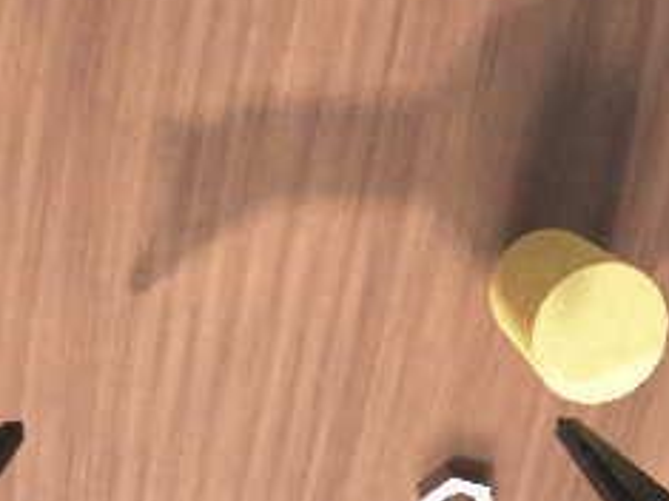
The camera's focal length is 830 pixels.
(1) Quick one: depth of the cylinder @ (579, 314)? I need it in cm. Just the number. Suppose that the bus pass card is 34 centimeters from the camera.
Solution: 17.6
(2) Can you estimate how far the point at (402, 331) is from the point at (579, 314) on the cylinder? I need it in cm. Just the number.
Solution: 5.6
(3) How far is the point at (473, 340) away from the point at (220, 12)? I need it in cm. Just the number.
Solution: 10.9
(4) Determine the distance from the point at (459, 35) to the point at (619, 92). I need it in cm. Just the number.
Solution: 4.6
